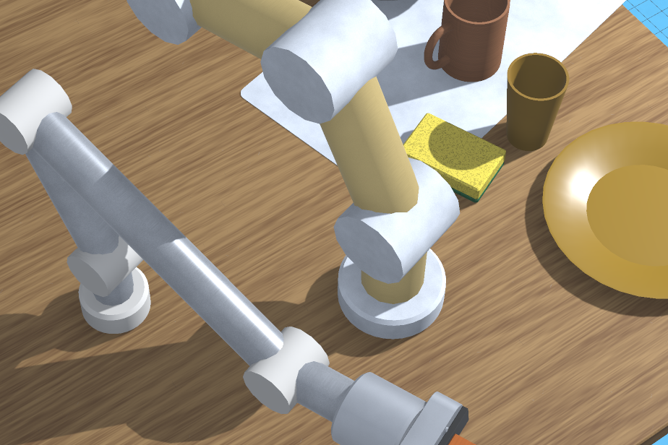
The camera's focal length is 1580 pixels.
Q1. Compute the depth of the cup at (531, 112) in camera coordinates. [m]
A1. 1.72m

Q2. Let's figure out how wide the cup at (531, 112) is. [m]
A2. 0.06m

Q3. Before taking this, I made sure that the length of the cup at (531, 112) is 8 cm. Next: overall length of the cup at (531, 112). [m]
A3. 0.08m

